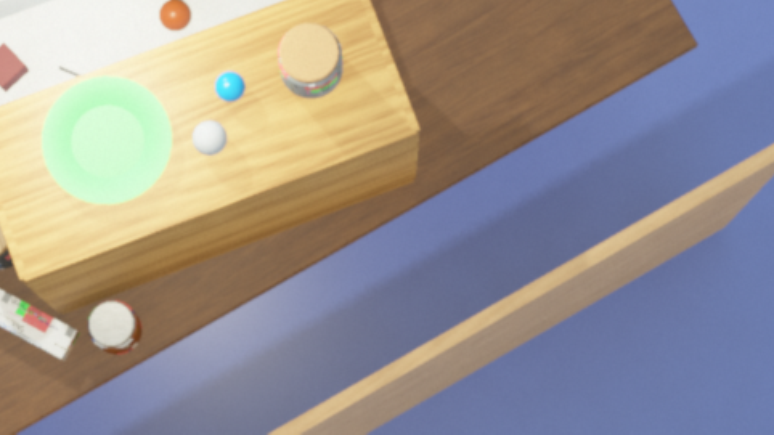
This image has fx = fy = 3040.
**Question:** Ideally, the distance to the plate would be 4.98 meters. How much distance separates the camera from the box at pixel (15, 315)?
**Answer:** About 4.13 meters.

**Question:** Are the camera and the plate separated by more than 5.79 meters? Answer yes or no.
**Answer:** No.

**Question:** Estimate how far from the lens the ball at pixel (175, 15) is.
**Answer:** About 3.89 meters.

